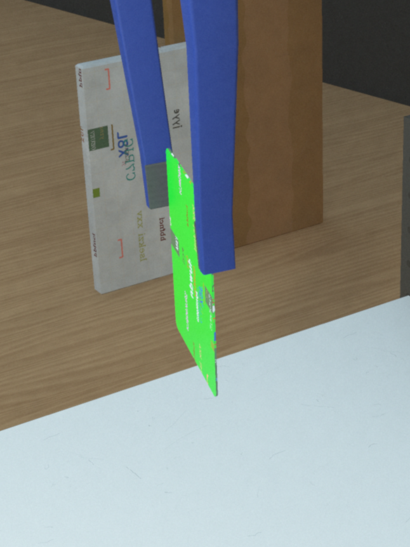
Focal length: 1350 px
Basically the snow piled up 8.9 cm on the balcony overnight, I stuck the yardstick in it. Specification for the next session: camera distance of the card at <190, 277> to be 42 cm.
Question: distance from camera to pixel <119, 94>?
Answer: 265 cm

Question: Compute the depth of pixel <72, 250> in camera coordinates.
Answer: 300.9 cm

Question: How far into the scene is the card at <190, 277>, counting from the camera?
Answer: 53.3 cm

